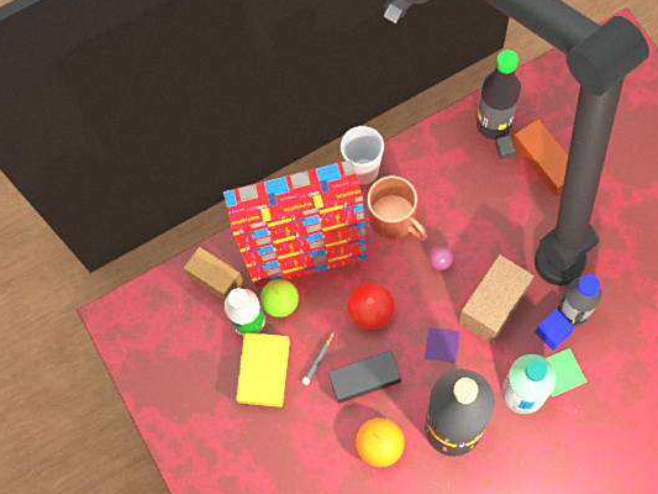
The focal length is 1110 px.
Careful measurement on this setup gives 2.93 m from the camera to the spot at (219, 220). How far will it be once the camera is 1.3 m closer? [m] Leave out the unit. 1.63
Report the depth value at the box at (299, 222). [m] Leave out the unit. 1.83
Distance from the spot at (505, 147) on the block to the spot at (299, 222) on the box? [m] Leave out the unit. 0.51
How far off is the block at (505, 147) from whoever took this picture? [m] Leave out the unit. 2.13
